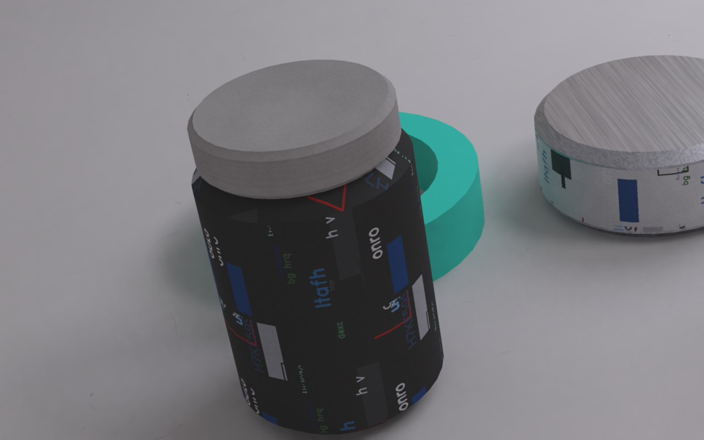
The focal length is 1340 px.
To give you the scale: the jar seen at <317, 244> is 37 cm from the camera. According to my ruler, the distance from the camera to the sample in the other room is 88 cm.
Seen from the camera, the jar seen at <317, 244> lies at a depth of 37 cm.
